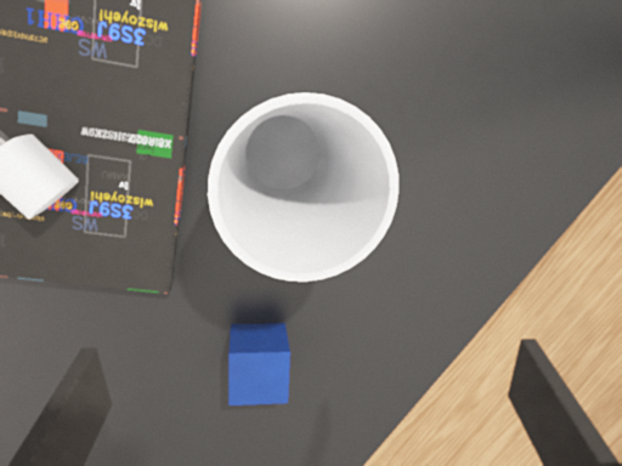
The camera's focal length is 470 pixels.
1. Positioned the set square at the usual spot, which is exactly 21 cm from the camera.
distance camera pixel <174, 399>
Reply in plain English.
The distance between the lens and pixel <174, 399> is 31.6 cm.
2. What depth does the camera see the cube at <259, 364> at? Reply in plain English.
The depth of the cube at <259, 364> is 27.6 cm.
